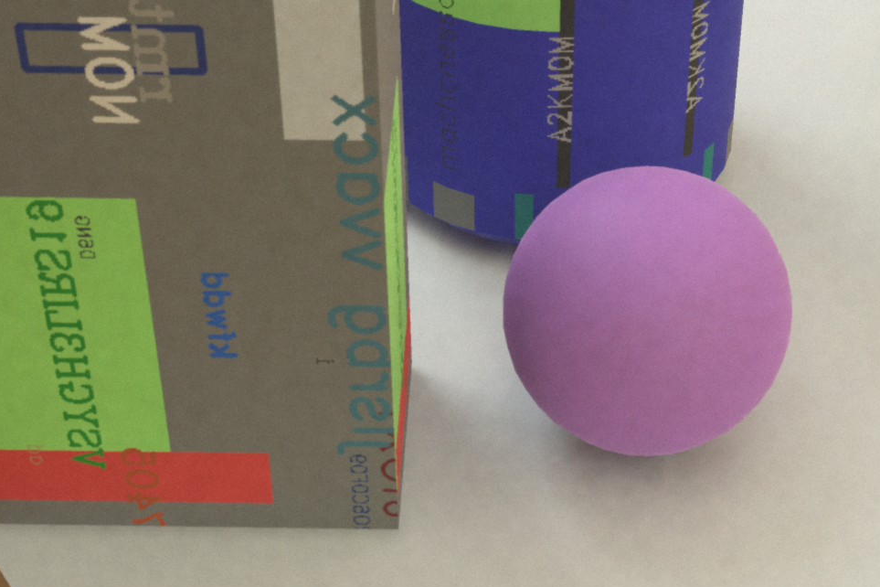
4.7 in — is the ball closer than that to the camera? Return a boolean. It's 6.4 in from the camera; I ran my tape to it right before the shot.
False.
